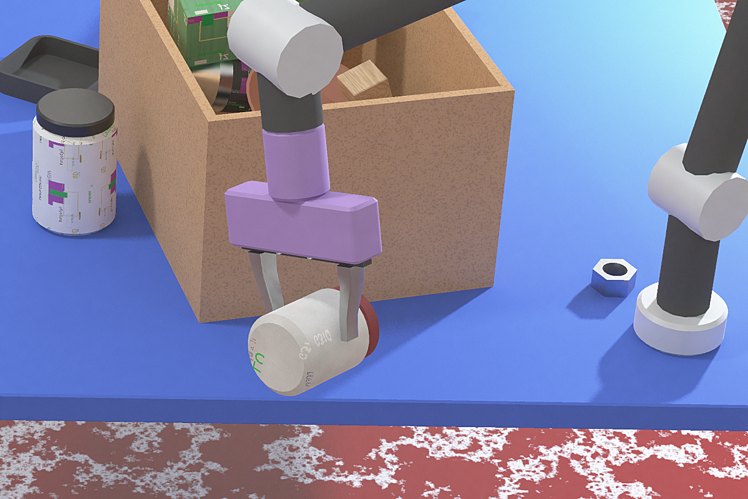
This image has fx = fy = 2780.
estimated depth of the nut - 8.9 feet
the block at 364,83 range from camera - 9.1 feet
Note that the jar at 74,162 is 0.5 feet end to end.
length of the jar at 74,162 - 0.5 feet
